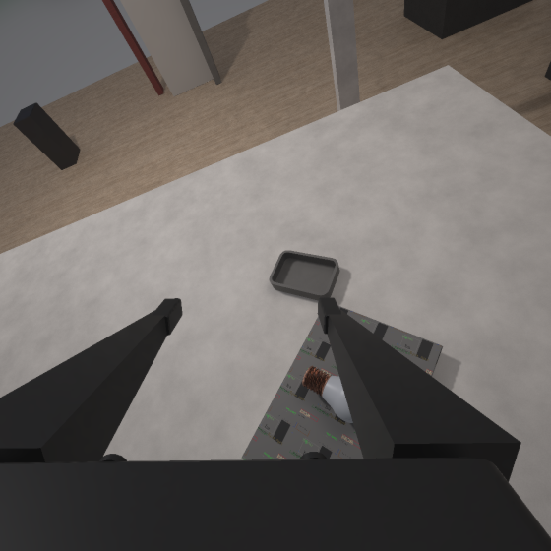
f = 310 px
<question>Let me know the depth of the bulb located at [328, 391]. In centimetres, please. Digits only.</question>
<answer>32.9</answer>
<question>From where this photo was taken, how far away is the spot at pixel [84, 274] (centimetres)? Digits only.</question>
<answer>64.4</answer>
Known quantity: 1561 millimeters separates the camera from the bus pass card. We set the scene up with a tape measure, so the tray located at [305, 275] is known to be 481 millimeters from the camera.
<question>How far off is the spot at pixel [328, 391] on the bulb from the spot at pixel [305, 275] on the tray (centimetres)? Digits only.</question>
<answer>19.6</answer>
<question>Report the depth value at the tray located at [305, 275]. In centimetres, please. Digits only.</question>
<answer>48.1</answer>
